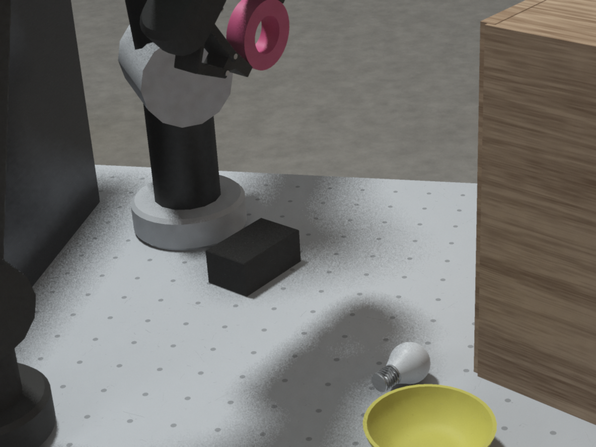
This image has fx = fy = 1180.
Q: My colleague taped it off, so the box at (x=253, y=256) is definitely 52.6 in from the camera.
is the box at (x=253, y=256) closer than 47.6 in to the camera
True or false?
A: false
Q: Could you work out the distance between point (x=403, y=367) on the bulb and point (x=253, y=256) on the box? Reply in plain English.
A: Straight-line distance, point (x=403, y=367) on the bulb to point (x=253, y=256) on the box: 10.4 in.
